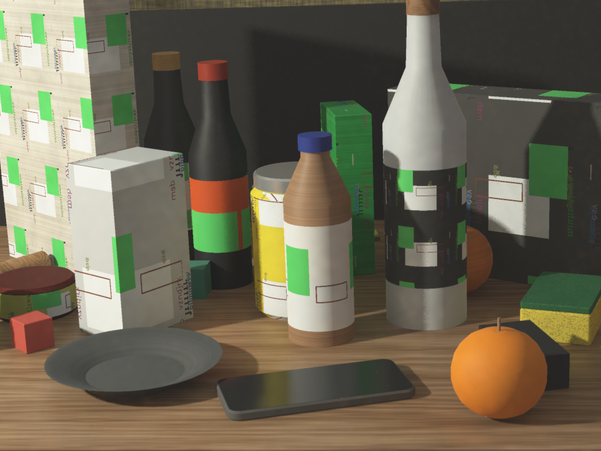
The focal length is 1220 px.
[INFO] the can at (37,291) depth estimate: 117.2 cm
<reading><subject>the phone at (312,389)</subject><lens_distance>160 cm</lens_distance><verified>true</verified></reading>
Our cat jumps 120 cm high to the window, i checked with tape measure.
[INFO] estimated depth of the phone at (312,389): 160 cm
